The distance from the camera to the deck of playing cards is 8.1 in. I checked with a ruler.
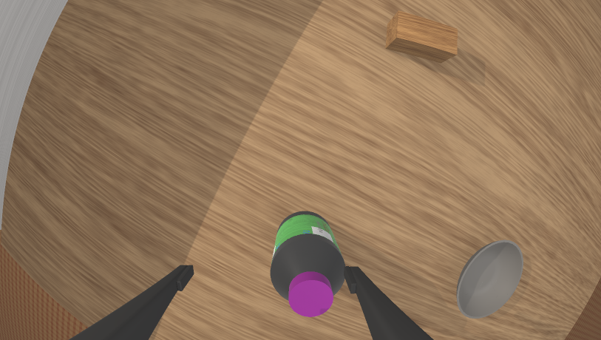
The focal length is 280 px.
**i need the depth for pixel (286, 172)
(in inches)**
Approx. 11.6 in.

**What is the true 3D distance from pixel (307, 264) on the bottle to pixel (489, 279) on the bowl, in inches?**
Approx. 11.6 in.

